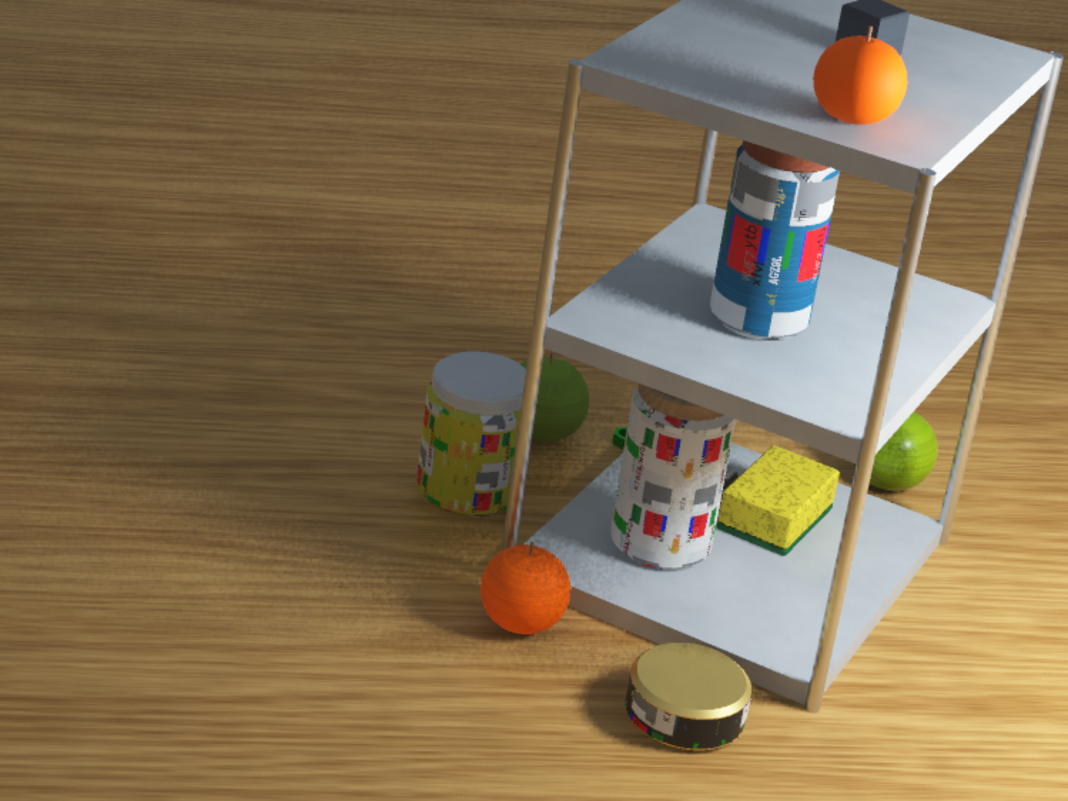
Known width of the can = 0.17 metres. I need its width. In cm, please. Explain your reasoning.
Actual size ≈ 17.0 cm (from the question)
So the width is 17.0 cm.
